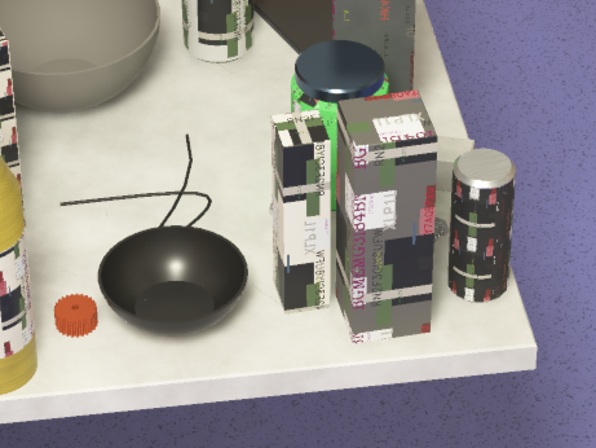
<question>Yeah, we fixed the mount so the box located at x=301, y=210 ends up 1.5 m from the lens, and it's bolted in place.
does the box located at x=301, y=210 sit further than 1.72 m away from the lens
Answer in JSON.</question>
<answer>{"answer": false}</answer>
